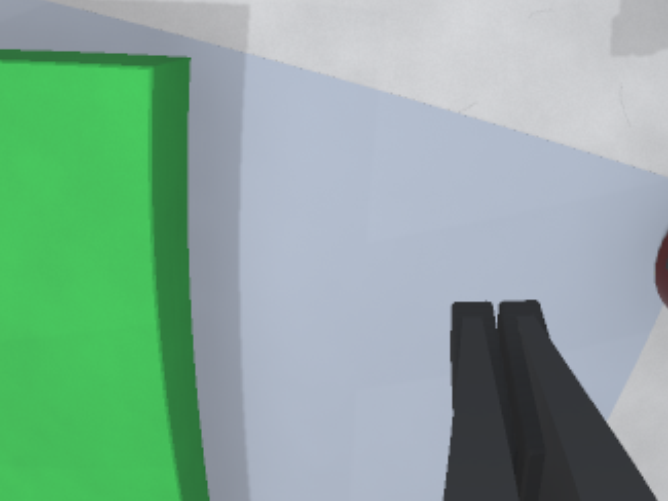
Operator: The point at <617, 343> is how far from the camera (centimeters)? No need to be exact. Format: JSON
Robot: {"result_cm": 22}
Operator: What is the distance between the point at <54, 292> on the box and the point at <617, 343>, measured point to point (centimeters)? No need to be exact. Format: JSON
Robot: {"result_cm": 21}
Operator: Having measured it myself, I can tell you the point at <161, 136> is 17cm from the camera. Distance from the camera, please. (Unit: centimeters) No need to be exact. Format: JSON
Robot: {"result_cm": 17}
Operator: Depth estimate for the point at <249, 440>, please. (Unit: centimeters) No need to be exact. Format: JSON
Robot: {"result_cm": 25}
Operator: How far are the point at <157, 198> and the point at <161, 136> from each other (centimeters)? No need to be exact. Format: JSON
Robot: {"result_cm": 2}
